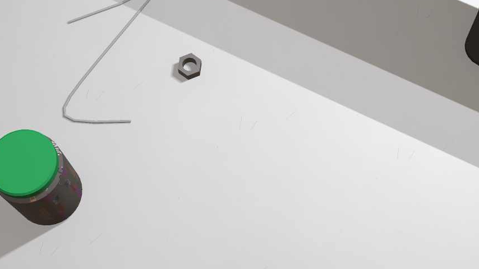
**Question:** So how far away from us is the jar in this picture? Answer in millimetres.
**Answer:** 805 mm

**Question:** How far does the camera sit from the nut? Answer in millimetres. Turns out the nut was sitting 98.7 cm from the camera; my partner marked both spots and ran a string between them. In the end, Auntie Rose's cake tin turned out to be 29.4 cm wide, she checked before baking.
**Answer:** 987 mm

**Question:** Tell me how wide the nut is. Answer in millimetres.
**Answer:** 27 mm

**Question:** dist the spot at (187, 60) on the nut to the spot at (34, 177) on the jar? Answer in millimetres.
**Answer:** 254 mm

